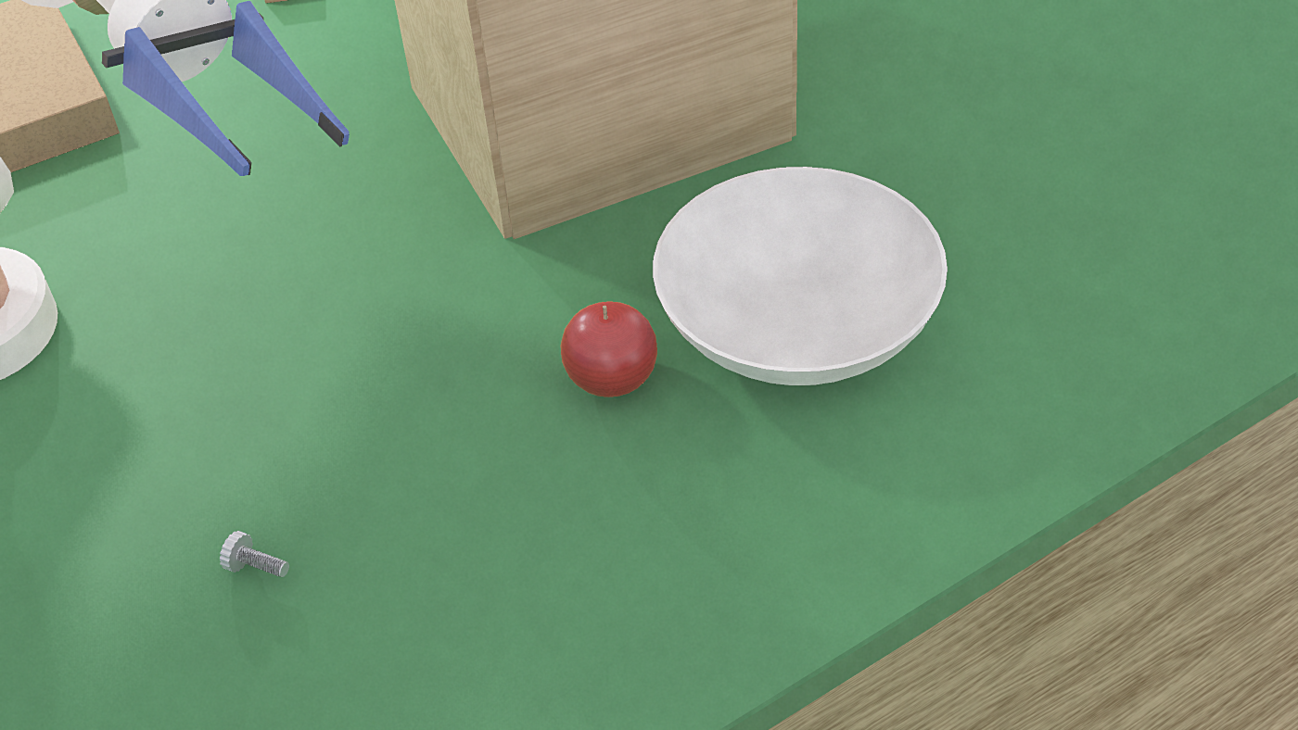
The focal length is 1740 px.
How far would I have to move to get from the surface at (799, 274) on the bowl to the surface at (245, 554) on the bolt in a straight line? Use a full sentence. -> Between the surface at (799, 274) on the bowl and the surface at (245, 554) on the bolt, the distance is 41.1 cm.
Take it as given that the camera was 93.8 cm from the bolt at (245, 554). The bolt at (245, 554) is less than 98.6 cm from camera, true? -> Yes
